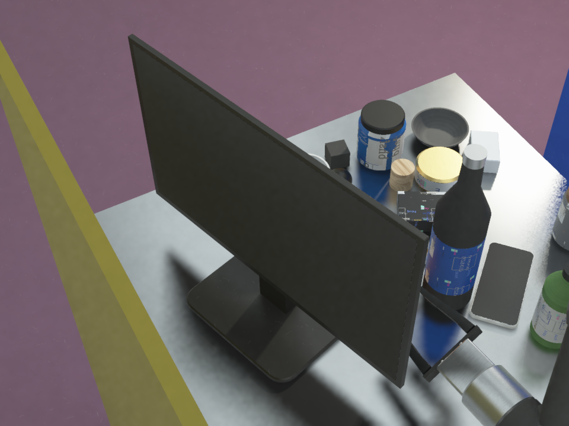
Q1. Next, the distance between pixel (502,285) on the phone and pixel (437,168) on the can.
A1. 237 millimetres

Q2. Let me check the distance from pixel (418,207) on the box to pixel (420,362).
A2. 339 millimetres

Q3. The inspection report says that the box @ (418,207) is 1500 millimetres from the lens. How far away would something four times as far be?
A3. 6000 millimetres

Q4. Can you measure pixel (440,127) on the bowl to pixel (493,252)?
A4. 305 millimetres

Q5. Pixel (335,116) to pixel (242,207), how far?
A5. 1544 millimetres

